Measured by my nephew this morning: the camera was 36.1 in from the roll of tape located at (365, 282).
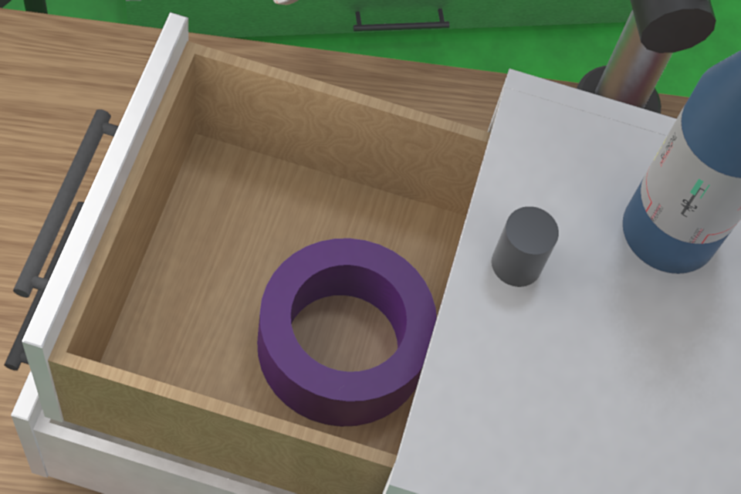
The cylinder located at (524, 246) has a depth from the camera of 30 in.
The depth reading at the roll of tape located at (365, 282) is 36.1 in.
